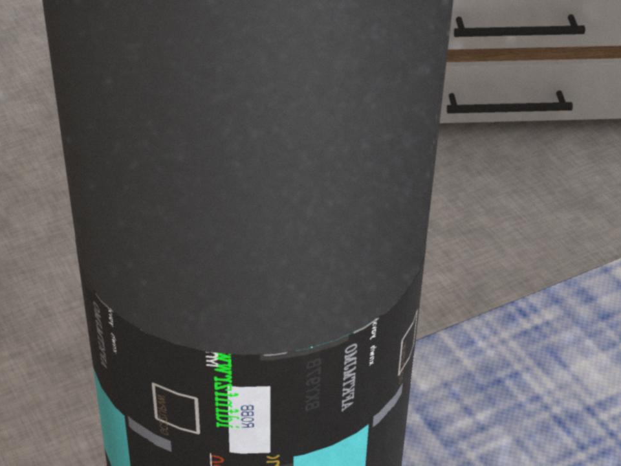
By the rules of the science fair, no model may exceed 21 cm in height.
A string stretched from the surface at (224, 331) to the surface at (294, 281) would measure 2 cm.
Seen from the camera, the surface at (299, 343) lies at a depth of 28 cm.
